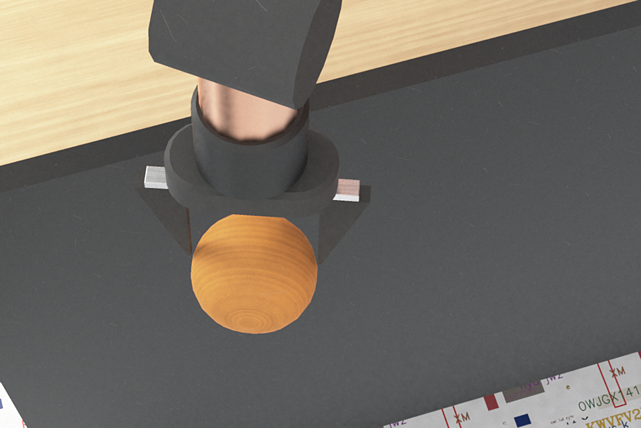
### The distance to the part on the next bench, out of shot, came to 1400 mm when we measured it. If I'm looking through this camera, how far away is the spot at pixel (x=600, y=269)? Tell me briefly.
About 1467 mm from the camera.

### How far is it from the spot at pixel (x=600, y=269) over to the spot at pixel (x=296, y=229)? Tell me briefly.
About 592 mm, straight-line.

